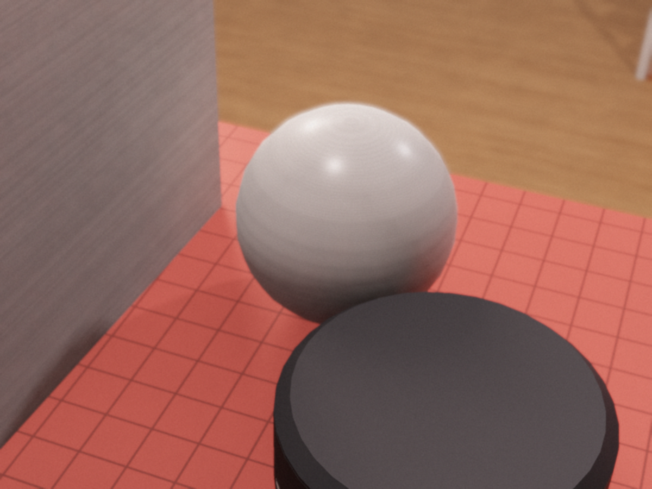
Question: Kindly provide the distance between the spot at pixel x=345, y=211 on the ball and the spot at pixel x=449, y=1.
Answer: 209.9 cm

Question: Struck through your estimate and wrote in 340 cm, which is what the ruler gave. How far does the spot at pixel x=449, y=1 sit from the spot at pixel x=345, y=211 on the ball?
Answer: 340 cm

